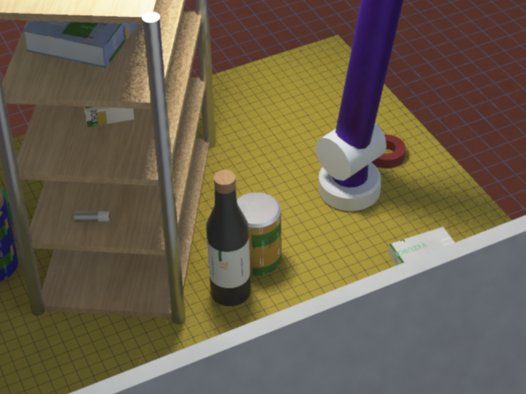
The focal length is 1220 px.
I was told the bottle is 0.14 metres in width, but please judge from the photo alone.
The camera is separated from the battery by 1.74 metres.
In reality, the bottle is 0.06 metres wide.
